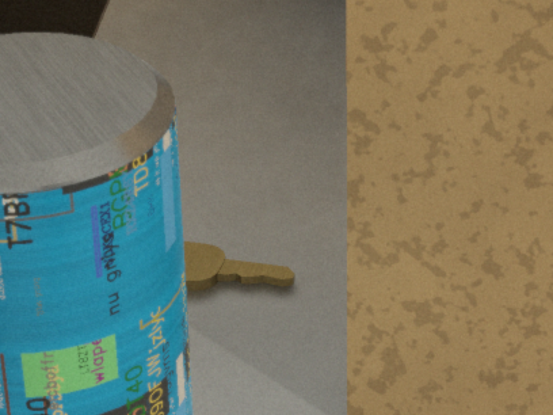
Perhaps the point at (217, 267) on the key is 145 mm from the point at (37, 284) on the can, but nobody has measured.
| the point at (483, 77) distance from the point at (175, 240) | 83 mm |
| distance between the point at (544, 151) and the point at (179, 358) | 104 mm |
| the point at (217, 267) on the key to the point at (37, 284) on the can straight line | 150 mm |
